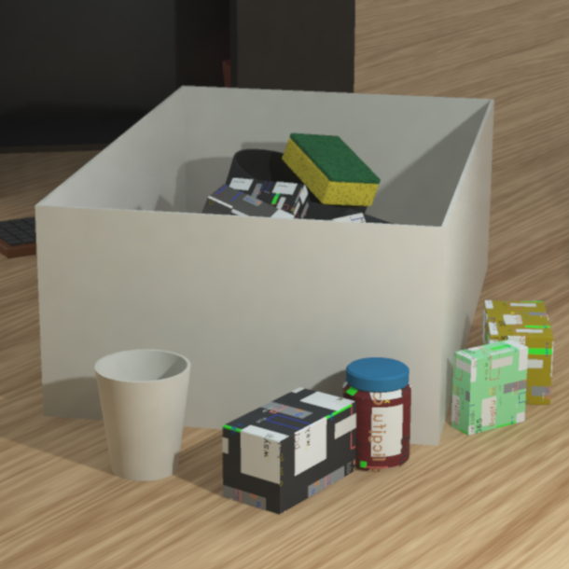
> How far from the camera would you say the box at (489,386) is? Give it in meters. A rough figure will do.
1.8 metres.
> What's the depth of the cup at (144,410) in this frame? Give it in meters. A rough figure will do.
1.6 metres.
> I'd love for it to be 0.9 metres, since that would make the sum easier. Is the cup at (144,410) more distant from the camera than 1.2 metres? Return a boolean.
True
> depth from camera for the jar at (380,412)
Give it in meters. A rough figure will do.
1.7 metres.
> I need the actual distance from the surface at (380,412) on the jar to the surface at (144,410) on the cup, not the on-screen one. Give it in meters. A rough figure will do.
0.2 metres.
